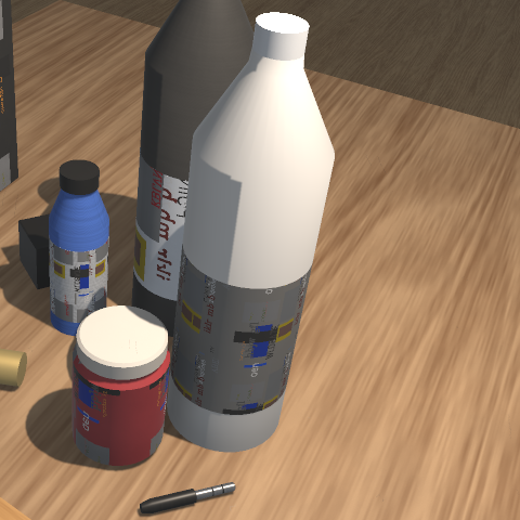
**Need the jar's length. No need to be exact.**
about 0.11 metres

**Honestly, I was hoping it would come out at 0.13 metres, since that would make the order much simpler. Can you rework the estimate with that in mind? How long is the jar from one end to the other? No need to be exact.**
about 0.11 metres

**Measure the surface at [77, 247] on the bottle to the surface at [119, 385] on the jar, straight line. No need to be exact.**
about 0.14 metres

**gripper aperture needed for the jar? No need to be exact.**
about 0.06 metres

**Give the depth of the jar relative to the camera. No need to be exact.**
about 0.56 metres

